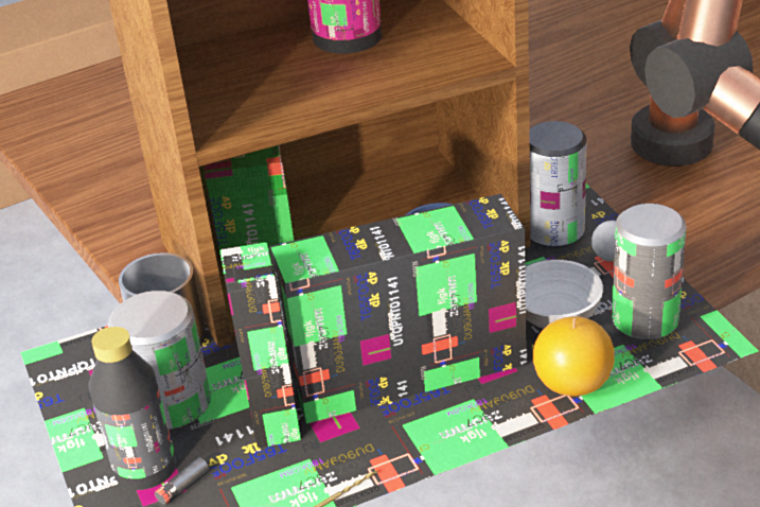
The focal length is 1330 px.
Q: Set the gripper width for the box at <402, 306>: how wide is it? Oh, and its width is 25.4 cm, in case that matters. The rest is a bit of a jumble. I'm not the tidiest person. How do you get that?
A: Real span = 25.4 cm (from the question)
So the width is 25.4 cm.
